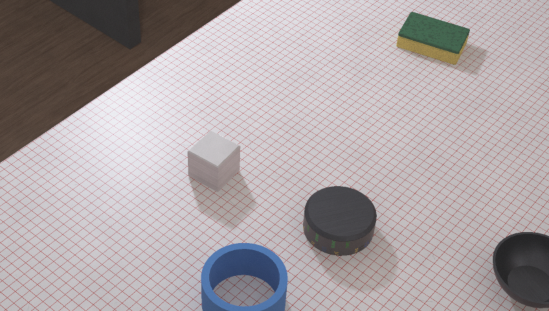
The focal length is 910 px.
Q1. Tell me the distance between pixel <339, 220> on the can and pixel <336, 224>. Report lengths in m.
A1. About 0.007 meters.

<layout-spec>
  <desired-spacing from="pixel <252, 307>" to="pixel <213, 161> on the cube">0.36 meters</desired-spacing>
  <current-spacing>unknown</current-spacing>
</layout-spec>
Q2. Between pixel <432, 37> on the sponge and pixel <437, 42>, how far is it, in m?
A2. About 0.012 meters apart.

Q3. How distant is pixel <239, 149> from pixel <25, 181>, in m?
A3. About 0.266 meters apart.

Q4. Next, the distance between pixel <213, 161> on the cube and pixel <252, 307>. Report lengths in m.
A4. About 0.217 meters apart.

